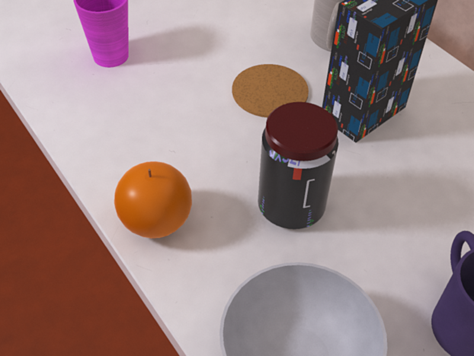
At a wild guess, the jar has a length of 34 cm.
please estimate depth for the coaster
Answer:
In camera coordinates, the coaster has a depth of 81.2 cm.
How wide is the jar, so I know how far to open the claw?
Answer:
Measured across, the jar comes to 7.2 cm.
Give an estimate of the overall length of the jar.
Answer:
The span of the jar along its longest direction is 13.5 cm.
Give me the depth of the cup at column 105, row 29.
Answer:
The depth of the cup at column 105, row 29 is 78.6 cm.
